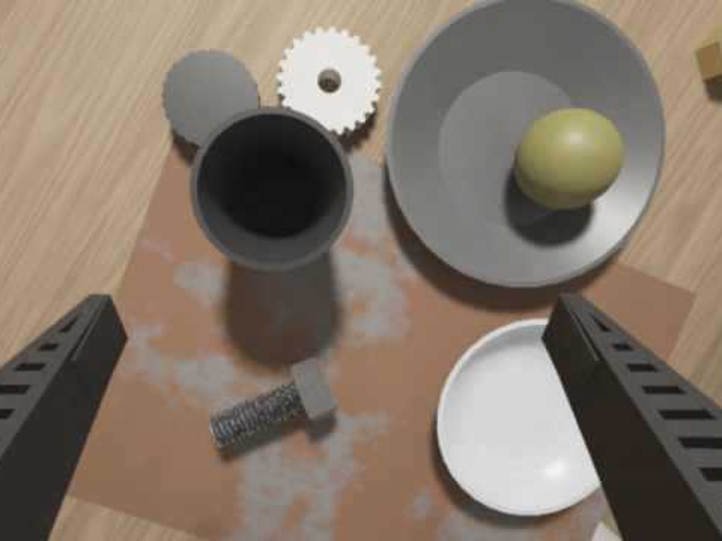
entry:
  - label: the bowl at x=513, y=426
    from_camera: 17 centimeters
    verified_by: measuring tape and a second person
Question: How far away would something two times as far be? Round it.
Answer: 34 centimeters

